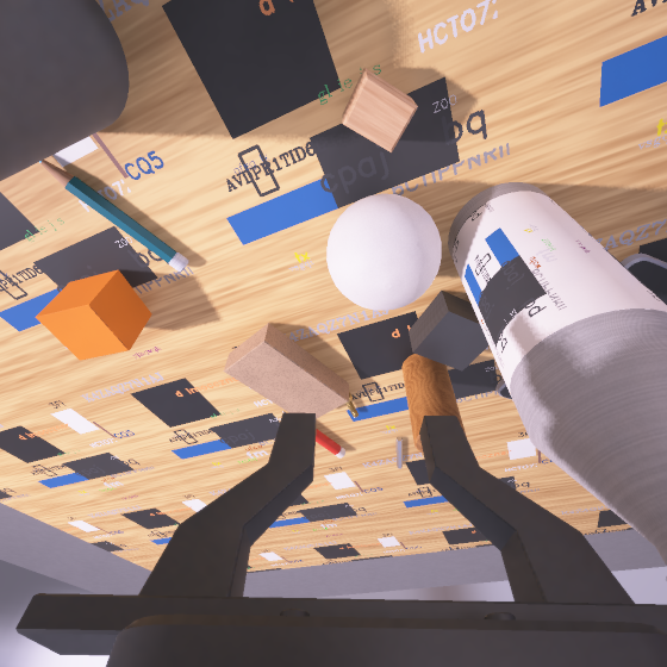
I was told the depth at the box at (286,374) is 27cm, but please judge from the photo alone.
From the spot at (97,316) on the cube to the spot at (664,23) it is 34.5cm.
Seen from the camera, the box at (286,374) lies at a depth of 30.6cm.
